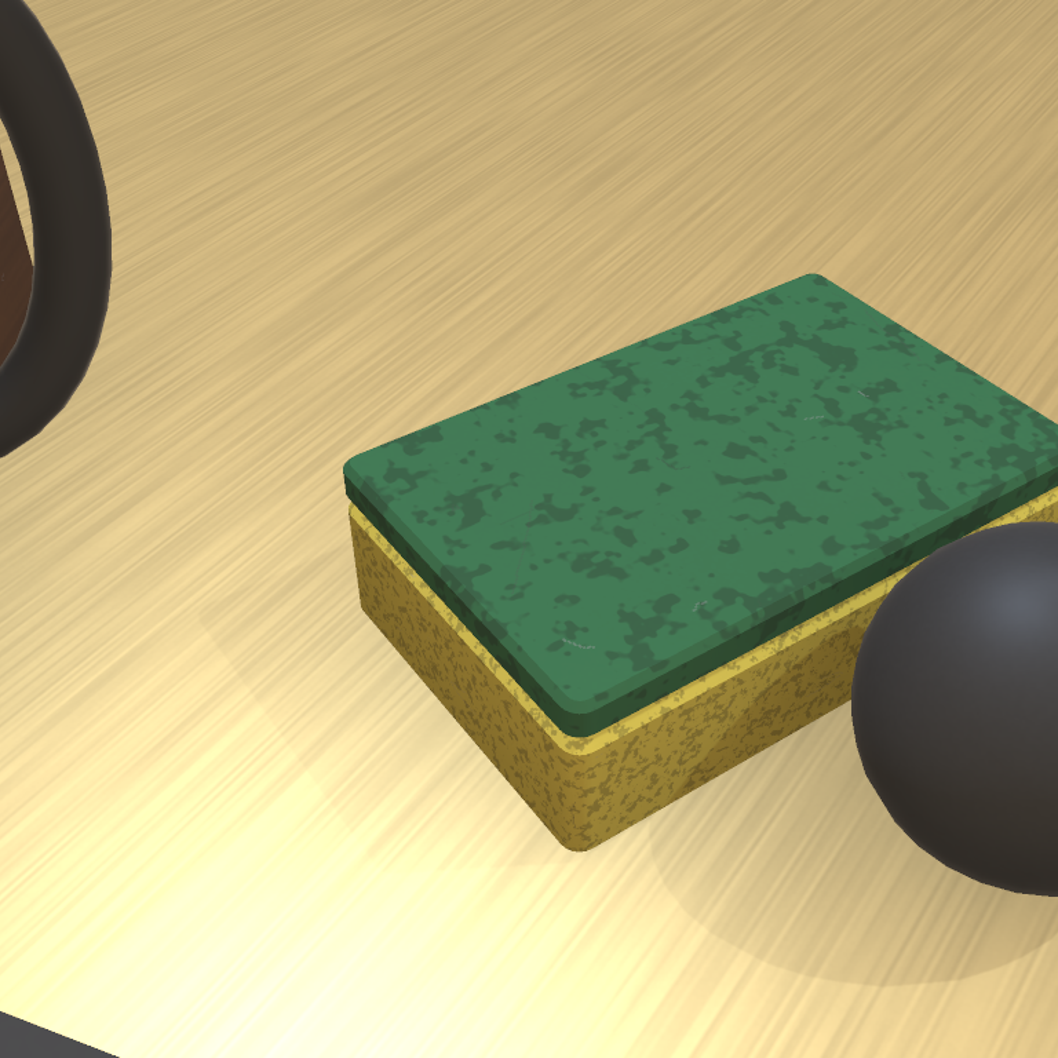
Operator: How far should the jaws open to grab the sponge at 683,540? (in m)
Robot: 0.06 metres.
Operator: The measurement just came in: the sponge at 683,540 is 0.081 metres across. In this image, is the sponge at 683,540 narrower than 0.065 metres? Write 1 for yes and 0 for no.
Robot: 0
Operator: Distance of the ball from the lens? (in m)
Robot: 0.201 metres.
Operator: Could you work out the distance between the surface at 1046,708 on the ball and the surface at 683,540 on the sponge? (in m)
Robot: 0.068 metres.
